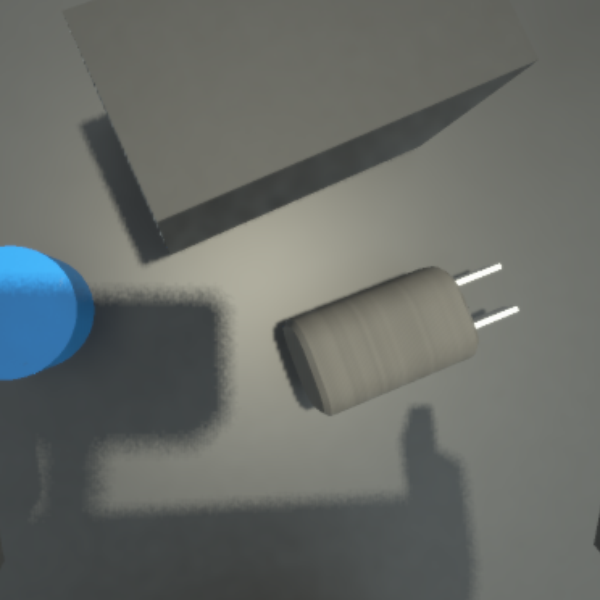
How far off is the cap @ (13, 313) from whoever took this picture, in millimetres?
118 mm
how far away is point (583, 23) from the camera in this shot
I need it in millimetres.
178 mm
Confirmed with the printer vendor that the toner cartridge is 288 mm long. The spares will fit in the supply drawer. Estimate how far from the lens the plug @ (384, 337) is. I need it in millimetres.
133 mm
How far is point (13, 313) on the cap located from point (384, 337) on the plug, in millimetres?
90 mm
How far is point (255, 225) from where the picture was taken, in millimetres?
153 mm
